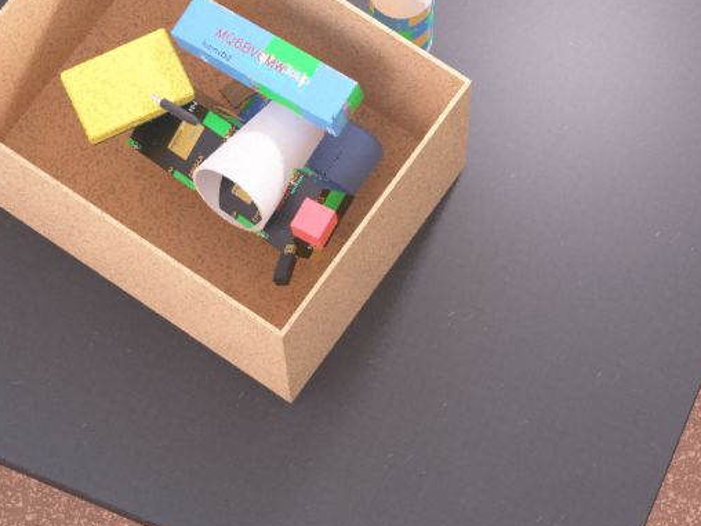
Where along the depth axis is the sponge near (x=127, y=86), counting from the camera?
Approx. 8 ft.
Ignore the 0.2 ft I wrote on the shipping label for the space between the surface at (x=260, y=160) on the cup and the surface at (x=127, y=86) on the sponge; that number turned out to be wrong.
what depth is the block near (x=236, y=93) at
Approx. 8.3 ft.
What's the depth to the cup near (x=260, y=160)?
Approx. 7.9 ft.
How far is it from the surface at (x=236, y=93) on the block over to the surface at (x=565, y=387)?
Approx. 1.4 ft.
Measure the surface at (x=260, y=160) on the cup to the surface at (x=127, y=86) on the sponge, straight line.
Approx. 0.5 ft.
